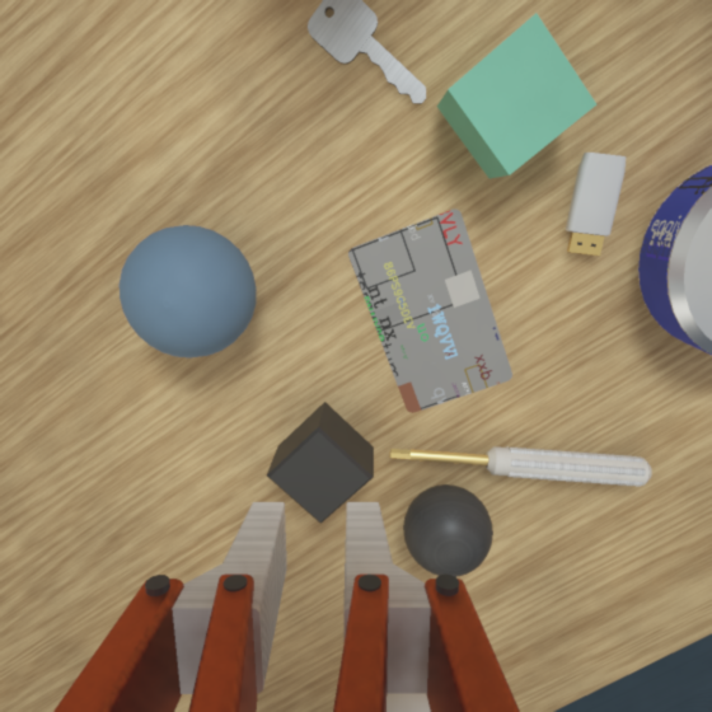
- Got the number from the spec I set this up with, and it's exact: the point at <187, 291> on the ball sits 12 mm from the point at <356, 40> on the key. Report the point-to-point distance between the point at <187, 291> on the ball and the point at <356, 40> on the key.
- It looks closer to 12.5 cm, so I'd double-check that 12 mm.
